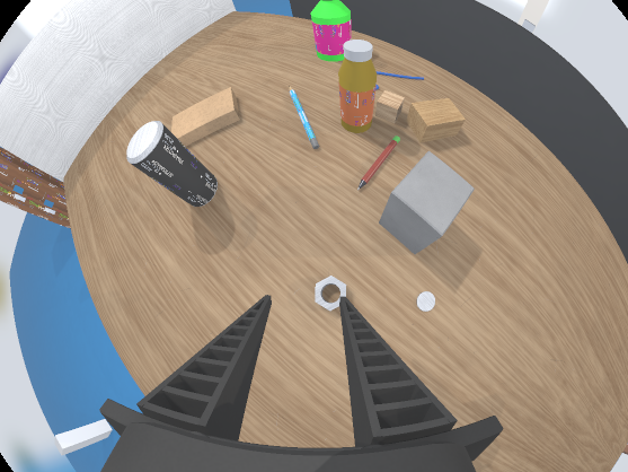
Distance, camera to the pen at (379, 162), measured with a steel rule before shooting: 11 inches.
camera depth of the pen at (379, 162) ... 11 inches
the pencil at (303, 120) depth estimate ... 12 inches
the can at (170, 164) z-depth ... 8 inches
